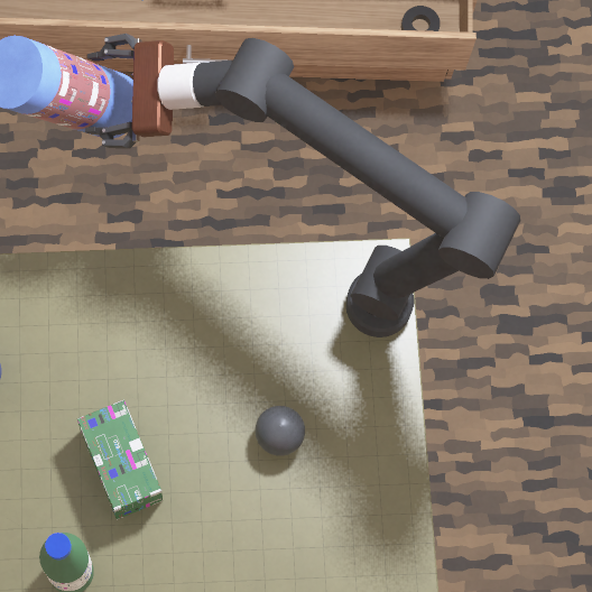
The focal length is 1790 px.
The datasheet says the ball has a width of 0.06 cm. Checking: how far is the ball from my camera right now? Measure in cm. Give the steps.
0.06 cm can't be right, so I'll go by the picture.
Real size ~ 6.3 cm
Endpoints: (256, 431), (304, 431)
Apparent size = 304 - 256 = 48 px
Distance from the camera = focal length * real size / apparent size = 1790 * 6.3 / 48 = 234.9 cm
